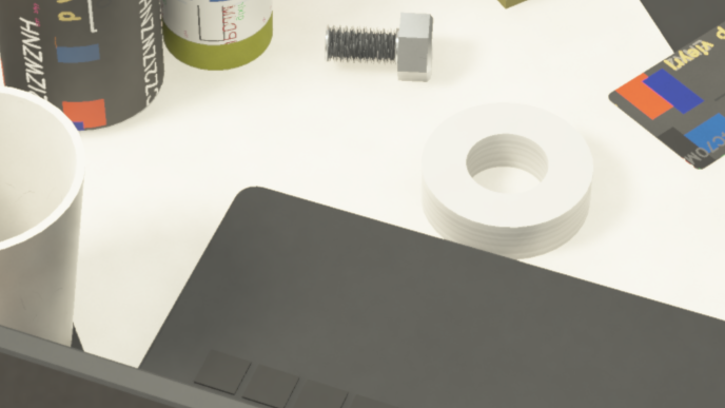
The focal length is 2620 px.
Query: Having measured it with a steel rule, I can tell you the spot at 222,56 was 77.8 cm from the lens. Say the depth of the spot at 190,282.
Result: approximately 71.5 cm
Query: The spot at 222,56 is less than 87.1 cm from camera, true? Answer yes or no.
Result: yes
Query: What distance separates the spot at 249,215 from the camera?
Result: approximately 73.1 cm
